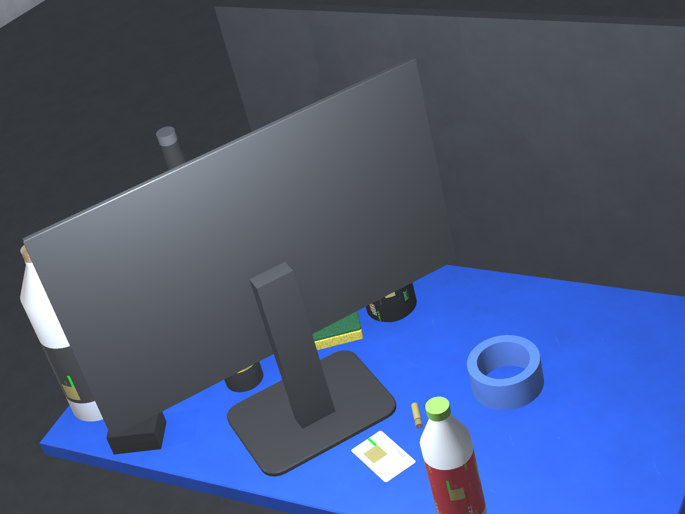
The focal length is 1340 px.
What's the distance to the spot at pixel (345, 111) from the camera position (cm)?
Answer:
175 cm
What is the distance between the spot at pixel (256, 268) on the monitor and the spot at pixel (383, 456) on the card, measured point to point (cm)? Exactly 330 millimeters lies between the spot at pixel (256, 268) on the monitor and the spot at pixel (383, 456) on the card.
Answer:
33 cm
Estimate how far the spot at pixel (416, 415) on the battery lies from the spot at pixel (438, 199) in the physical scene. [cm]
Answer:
31 cm
